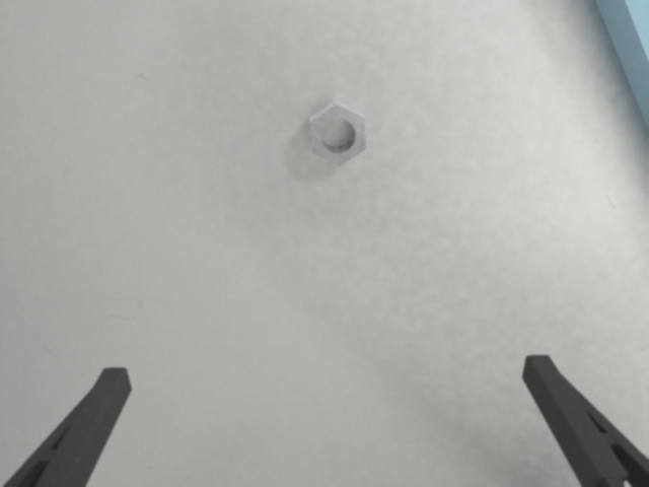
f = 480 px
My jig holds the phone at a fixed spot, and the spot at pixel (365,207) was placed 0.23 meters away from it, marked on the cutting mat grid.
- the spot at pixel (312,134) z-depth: 0.203 meters.
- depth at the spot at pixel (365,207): 0.23 meters.
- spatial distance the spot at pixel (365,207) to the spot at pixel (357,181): 0.014 meters.
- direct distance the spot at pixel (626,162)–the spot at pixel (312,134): 0.147 meters.
